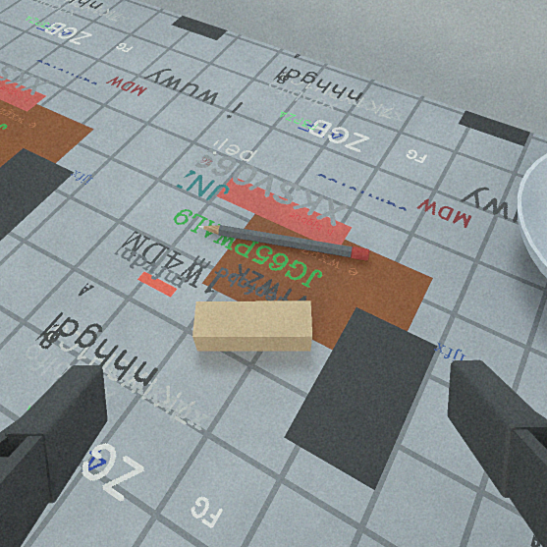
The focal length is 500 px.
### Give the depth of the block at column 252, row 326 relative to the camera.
approximately 342 mm

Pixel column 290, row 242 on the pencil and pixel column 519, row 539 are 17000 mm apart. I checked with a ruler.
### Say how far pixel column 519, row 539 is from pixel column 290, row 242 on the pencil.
That 17000 mm doesn't fit this picture. I'd estimate 248 mm.

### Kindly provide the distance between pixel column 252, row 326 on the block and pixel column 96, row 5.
approximately 491 mm

